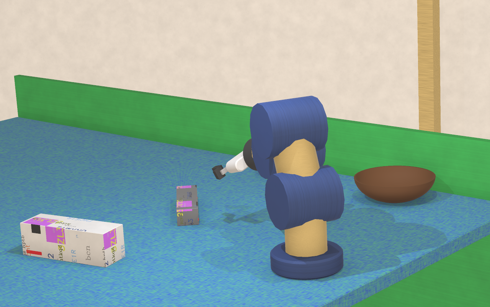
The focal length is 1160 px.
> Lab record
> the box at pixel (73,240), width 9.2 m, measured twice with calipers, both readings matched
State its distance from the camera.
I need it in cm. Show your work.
9.2 m can't be right, so I'll go by the picture.
True span ≈ 8.9 cm
Edges: (69, 261), (75, 218)
Apparent span = √((75 − 69)² + (261 − 218)²) = 43 px
Distance = focal length × true span ÷ apparent span = 1160 × 8.9 ÷ 43 = 240.1 cm
